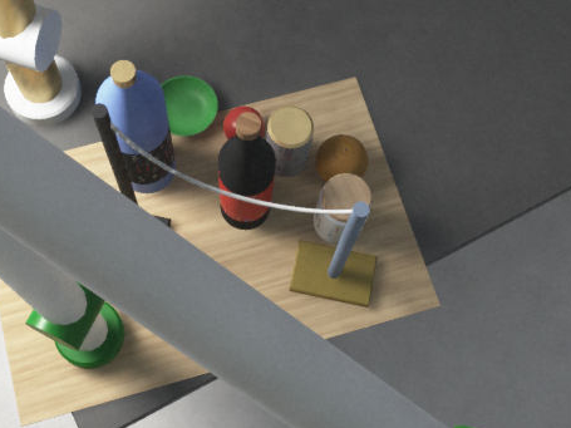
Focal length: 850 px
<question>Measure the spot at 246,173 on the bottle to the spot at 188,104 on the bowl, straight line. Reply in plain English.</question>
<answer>Just about 297 mm.</answer>
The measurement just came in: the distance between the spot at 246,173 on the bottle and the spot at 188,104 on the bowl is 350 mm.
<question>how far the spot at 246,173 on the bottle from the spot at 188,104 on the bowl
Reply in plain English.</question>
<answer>350 mm</answer>
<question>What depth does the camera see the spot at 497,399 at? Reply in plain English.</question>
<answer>Depth: 2305 mm.</answer>
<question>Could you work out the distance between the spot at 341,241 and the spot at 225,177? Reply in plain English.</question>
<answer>I get 203 mm.</answer>
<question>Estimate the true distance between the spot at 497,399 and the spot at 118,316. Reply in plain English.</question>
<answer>1266 mm</answer>
